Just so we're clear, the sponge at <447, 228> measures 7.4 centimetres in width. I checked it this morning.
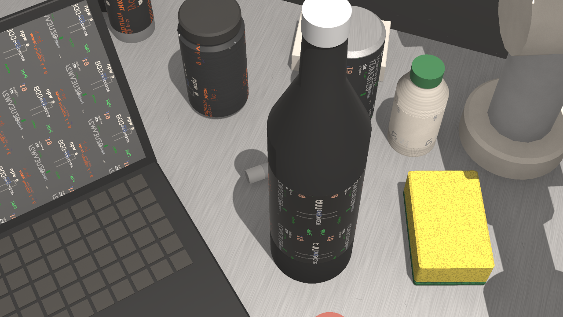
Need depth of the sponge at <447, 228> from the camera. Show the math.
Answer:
Real size = 7.4 cm (from the question)
Edges: (407, 232), (486, 223)
Size in the image = √((486 - 407)² + (232 - 223)²) = 80 px
Focal length ≈ 750 px
Distance from the camera = focal length · real size / size in the image = 750 · 7.4 / 80 = 69.4 cm
